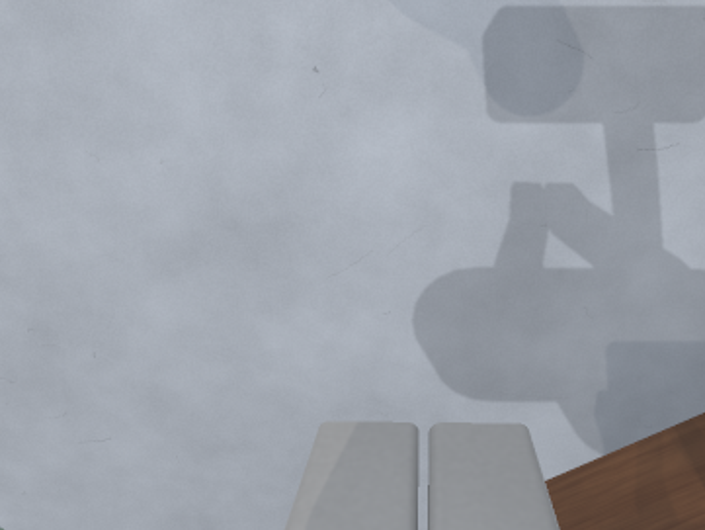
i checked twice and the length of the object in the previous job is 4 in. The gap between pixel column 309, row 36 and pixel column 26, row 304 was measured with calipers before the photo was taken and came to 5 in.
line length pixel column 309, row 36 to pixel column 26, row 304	5 in.
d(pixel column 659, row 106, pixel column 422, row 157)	3 in.
